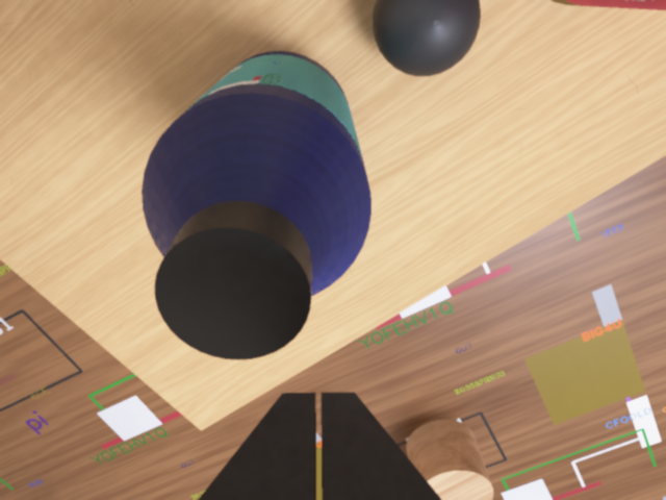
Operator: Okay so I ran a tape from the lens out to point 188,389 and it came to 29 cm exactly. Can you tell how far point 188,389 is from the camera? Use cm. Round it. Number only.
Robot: 29
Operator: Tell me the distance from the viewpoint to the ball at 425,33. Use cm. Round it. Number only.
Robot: 17
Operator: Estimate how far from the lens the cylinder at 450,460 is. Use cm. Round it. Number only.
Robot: 28
